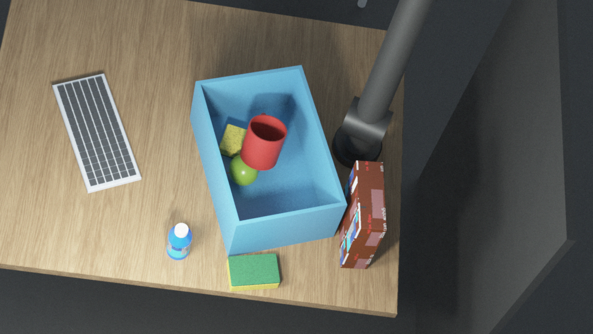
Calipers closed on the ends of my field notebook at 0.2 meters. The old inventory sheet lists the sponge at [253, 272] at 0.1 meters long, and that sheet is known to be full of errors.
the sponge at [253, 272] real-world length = 0.12 meters
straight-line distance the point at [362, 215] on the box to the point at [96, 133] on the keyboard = 0.69 meters
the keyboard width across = 0.13 meters
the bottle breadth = 0.05 meters
